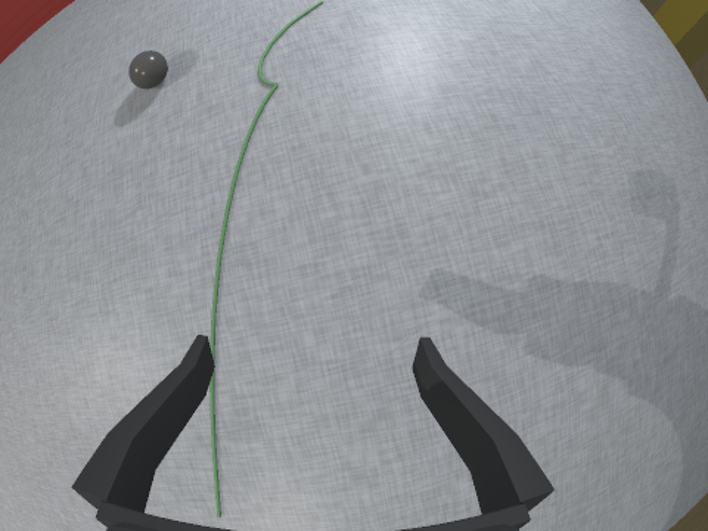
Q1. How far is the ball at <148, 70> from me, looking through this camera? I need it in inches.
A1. Approximately 8.5 in.

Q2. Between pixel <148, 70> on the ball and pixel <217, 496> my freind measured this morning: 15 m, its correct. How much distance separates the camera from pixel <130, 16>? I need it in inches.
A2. Approximately 10.6 in.

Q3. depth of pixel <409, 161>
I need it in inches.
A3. Approximately 9.1 in.

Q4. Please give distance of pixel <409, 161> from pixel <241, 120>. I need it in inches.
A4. Approximately 5.5 in.

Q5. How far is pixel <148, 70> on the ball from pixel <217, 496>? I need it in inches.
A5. About 14.6 in, going by the photo. Is 15 m a typo?

